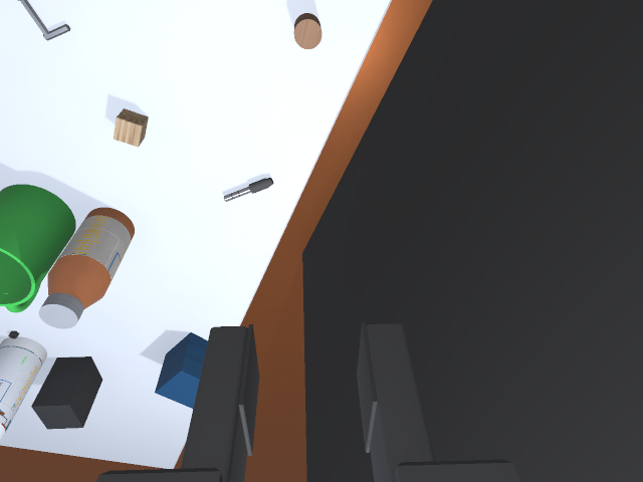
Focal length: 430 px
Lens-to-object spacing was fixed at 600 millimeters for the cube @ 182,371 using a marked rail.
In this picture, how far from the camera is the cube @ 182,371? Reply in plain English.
I'll go with the given 600 millimeters.
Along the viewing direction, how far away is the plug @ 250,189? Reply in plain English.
That's 495 millimeters.
